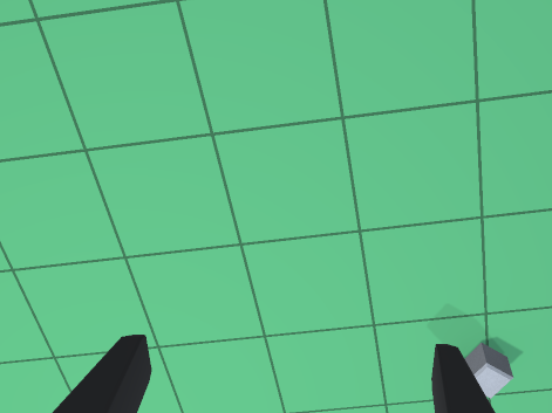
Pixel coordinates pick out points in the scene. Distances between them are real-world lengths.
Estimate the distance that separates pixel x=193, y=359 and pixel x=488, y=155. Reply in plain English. roughly 18.2 cm
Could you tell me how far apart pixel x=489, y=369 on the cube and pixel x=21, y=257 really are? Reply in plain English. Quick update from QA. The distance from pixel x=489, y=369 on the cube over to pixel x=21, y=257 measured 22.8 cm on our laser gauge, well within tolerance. It comes to 22.8 cm.
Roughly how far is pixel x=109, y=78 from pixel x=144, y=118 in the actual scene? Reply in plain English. Straight line: 2.1 cm.
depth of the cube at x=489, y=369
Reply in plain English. 29.7 cm.
